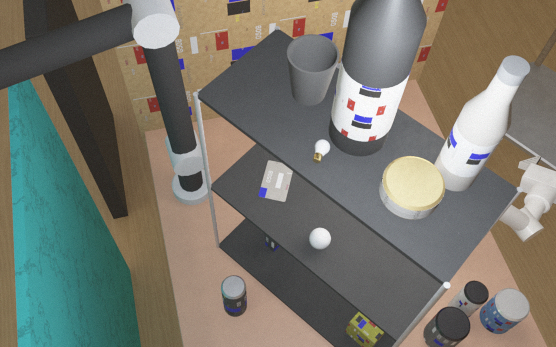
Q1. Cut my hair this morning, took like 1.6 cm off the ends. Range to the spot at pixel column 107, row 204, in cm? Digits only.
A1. 234.4

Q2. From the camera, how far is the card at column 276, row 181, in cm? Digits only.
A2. 114.4

